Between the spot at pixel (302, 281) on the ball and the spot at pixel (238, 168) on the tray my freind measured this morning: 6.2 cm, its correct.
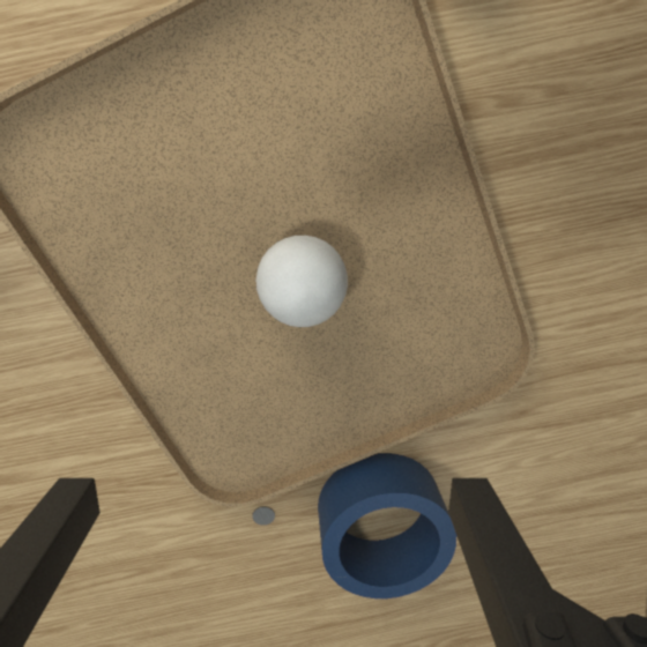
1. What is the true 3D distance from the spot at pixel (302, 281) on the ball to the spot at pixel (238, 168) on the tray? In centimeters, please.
6.2
